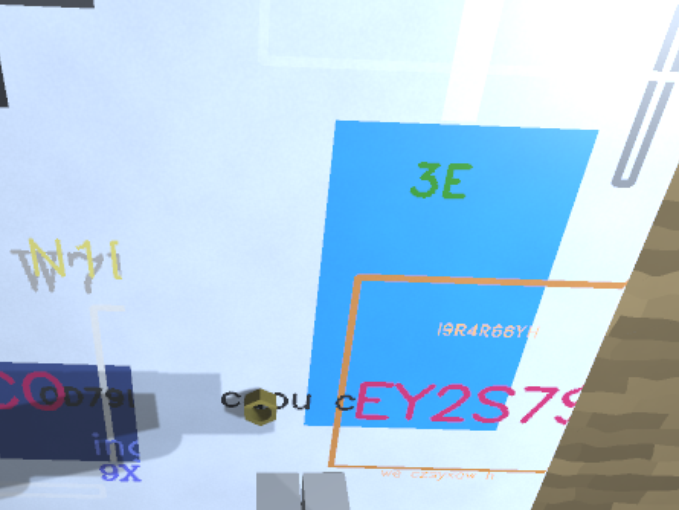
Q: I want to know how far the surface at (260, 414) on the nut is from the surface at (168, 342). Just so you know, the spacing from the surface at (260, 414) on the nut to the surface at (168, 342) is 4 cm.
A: 4 cm
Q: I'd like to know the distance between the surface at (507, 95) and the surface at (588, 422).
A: 125.4 cm
